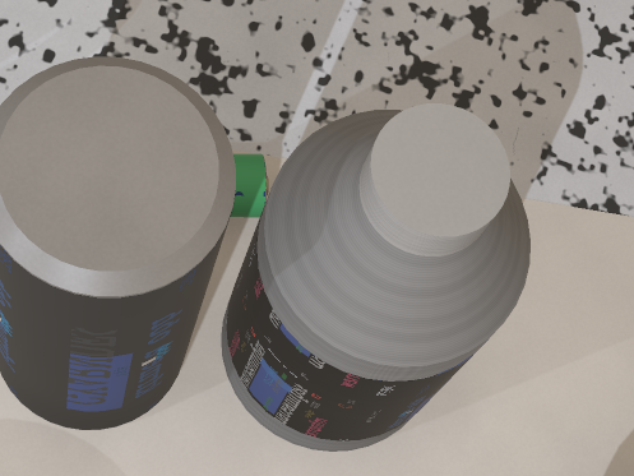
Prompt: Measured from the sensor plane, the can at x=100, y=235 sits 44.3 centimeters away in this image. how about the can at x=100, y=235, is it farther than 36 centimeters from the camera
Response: yes

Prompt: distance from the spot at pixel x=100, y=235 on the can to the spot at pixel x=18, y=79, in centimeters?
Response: 22.4 centimeters

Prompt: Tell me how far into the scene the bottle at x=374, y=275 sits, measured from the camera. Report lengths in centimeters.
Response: 48 centimeters

